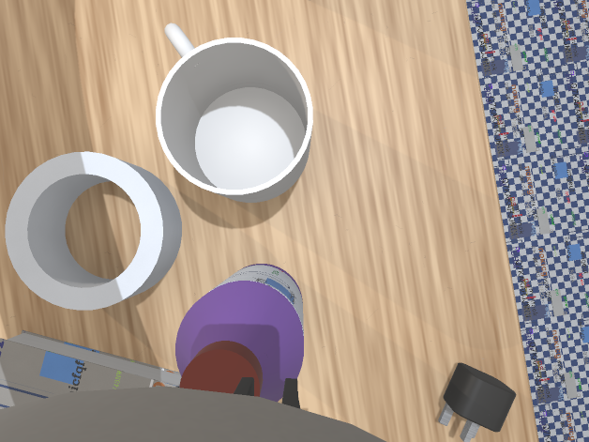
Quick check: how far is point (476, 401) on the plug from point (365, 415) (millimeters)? 84
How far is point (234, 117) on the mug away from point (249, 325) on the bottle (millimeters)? 195
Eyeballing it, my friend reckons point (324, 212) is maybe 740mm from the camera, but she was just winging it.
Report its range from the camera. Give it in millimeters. 348
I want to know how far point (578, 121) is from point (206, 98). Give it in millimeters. 1248
